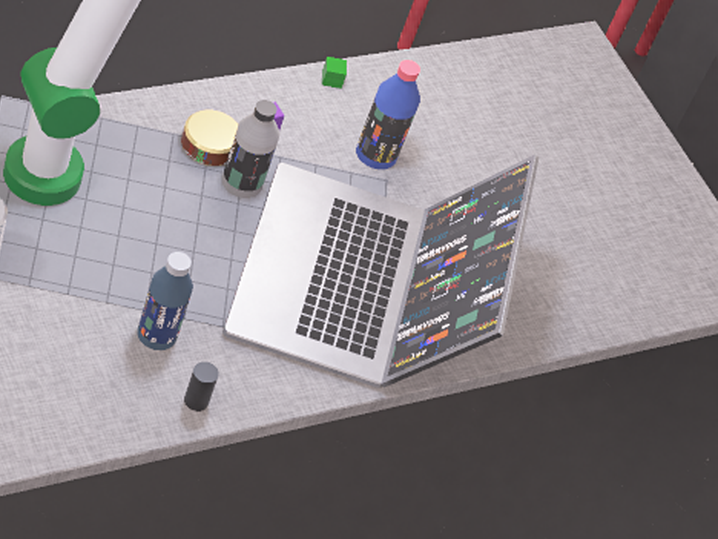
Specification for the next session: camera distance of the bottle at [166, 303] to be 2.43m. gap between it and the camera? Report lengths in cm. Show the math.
Physical size ≈ 5.3 cm
Edge pixels: (147, 294), (186, 306)
Size in pixels = √((186 − 147)² + (306 − 294)²) = 41 px
Focal length ≈ 2100 px
Distance from the camera = focal length × physical size / size in pixels = 2100 × 5.3 / 41 = 271.5 cm
